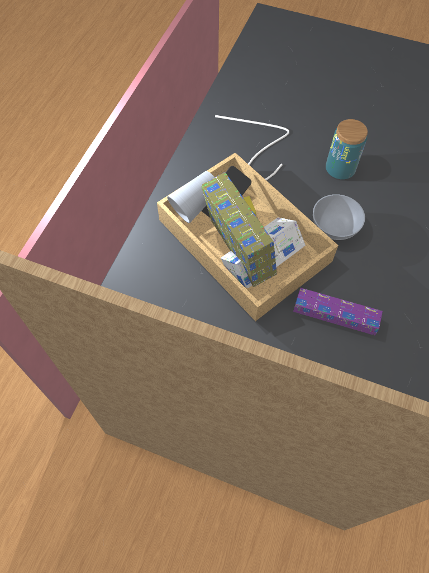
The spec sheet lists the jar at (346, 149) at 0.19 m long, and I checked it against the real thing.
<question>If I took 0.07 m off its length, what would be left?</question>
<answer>0.12 m.</answer>
